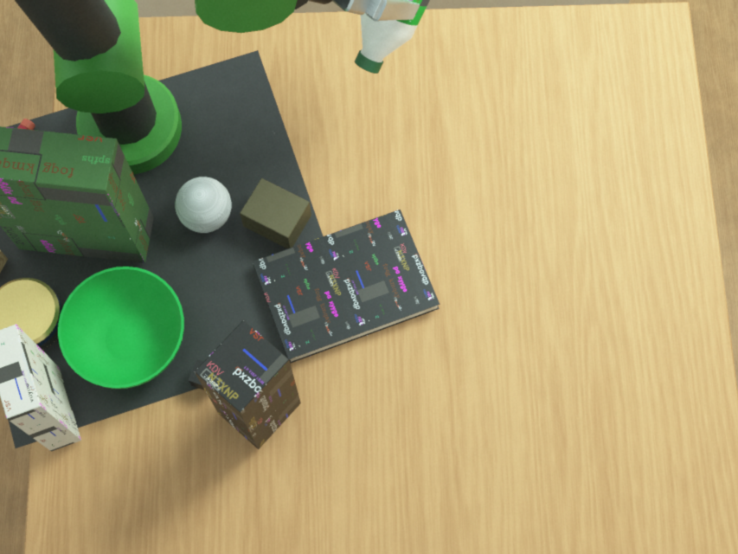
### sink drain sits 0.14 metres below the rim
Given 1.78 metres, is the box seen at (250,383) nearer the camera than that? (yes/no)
Yes

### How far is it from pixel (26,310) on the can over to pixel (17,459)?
0.85 metres

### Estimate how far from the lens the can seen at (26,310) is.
1.41 metres

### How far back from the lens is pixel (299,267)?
1.44 metres

